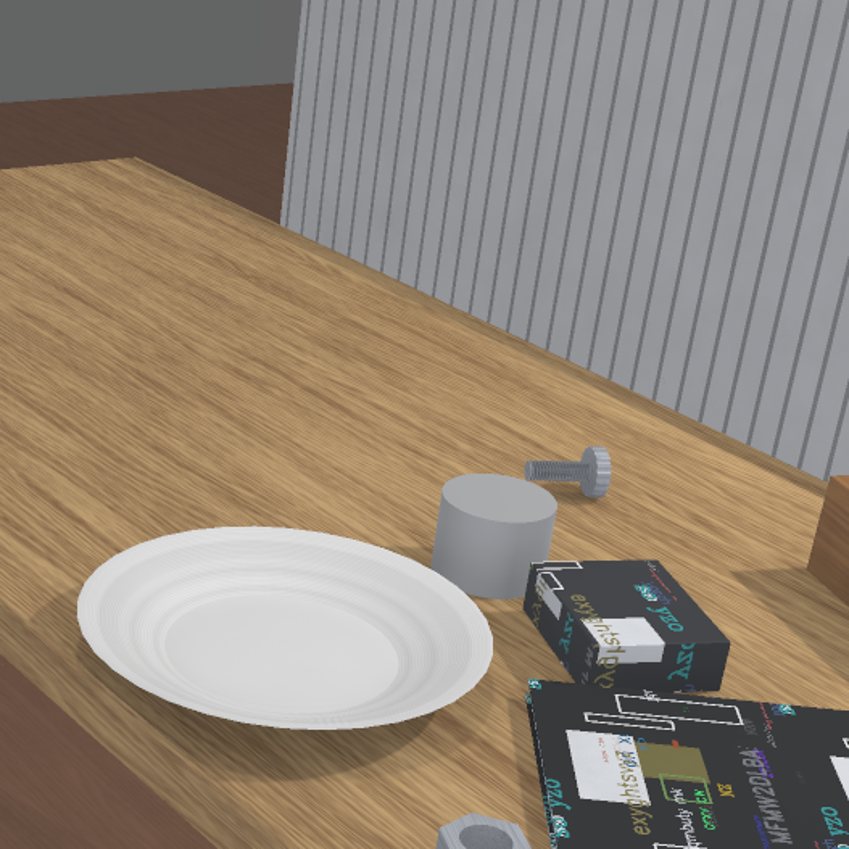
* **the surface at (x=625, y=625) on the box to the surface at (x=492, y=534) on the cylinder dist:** 3.5 inches.
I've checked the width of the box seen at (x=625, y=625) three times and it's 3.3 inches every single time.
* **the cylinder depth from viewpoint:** 35.3 inches.
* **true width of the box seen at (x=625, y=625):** 3.3 inches.
